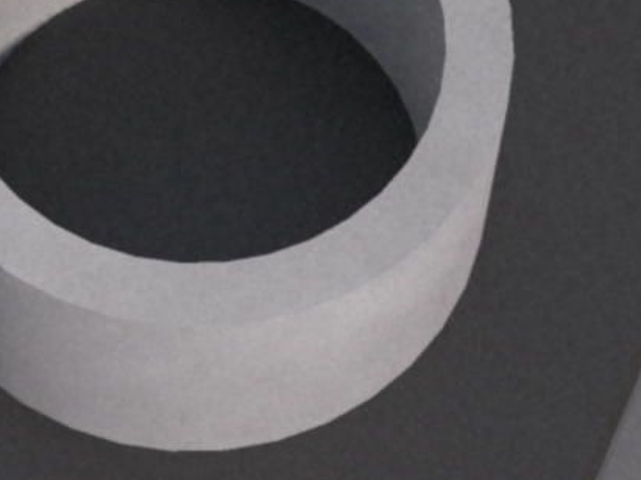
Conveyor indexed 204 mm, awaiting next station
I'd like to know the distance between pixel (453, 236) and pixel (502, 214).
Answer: 45 mm
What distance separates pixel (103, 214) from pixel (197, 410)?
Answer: 47 mm
